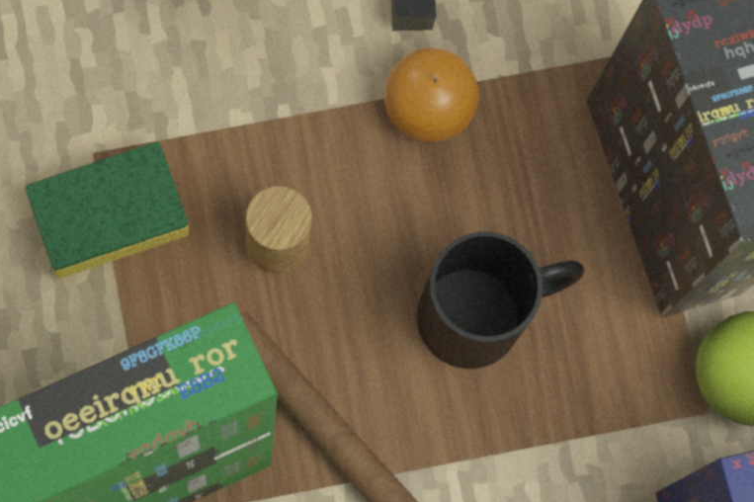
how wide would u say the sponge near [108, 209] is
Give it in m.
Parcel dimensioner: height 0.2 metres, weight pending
Approx. 0.066 metres.
